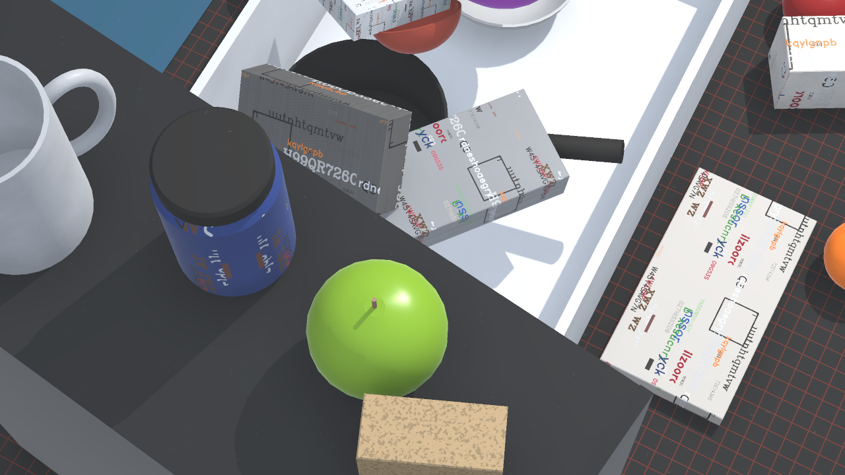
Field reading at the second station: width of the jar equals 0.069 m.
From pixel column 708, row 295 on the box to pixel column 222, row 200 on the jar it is 0.762 m.
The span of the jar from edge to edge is 0.069 m.
